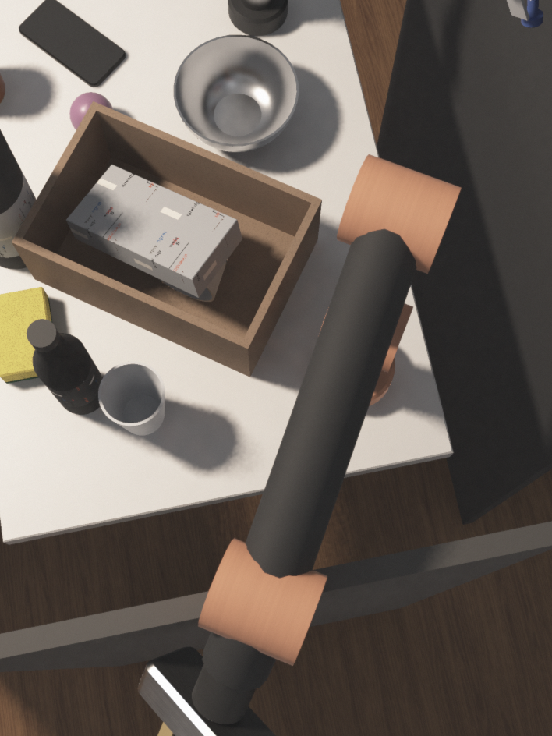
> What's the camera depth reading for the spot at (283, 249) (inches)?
51.3 inches
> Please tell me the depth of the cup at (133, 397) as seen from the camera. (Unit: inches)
49.1 inches
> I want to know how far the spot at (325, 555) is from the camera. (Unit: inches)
81.7 inches
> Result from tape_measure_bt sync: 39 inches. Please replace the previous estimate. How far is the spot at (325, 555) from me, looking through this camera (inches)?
39 inches
